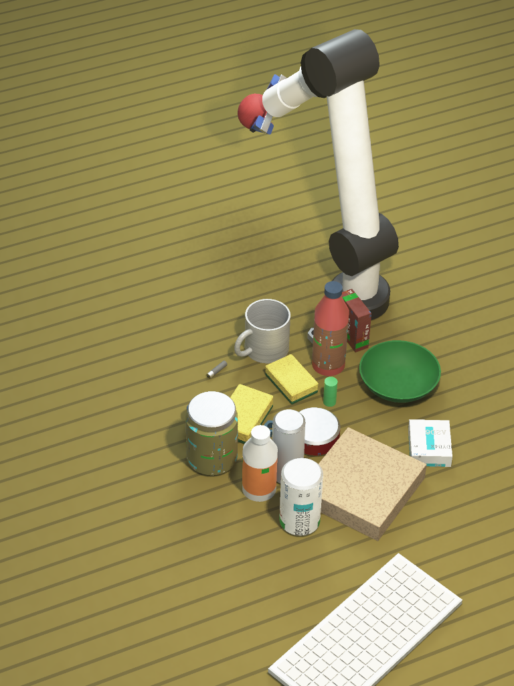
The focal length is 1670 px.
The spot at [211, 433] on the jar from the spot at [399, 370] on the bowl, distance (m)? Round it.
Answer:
Roughly 0.4 metres in a straight line.
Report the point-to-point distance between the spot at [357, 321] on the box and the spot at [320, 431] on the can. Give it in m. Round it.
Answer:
I'd say 0.2 metres.
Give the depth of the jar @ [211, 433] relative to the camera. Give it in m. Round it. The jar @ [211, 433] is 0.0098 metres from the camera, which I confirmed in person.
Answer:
That 0.0098 metres doesn't fit this picture. I'd estimate 2.7 metres.
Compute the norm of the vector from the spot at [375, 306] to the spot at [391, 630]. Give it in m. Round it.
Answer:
The distance is about 0.7 metres.
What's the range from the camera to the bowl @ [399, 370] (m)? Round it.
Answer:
Around 2.9 metres.
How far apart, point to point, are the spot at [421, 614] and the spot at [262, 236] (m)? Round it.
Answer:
roughly 0.9 metres
